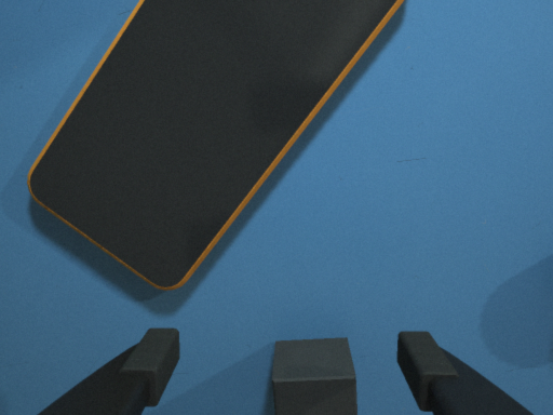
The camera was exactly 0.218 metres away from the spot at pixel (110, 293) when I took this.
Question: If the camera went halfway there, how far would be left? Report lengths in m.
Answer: 0.109

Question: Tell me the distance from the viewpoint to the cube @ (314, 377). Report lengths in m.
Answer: 0.187

